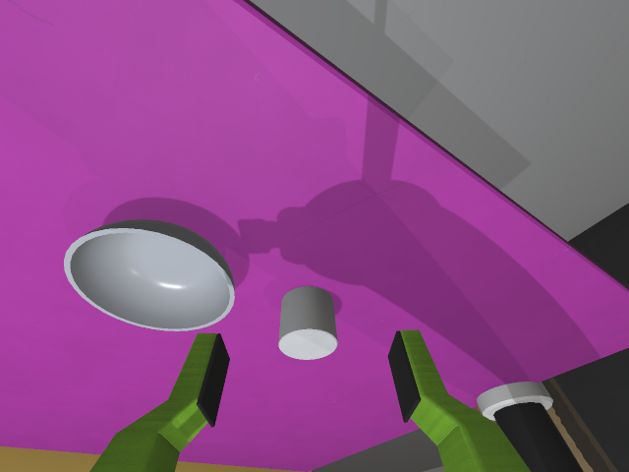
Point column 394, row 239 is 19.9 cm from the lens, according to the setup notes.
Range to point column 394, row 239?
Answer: 19.9 cm
